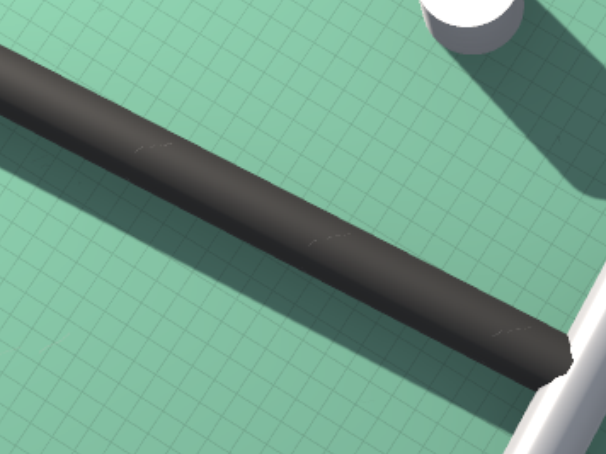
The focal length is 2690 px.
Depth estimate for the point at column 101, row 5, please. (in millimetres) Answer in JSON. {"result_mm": 1077}
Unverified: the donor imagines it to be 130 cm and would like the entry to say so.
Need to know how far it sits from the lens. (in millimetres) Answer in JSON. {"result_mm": 1077}
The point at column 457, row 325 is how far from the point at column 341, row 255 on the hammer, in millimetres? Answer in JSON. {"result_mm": 51}
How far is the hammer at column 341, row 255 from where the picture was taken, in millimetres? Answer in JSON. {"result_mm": 1014}
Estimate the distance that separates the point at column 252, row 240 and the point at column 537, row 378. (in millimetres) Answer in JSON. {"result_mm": 121}
